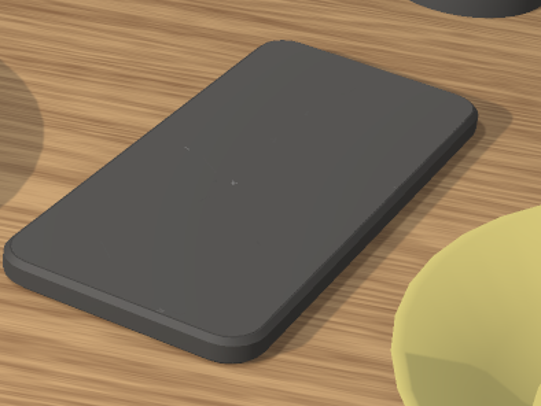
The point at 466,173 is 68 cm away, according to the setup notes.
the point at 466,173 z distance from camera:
68 cm
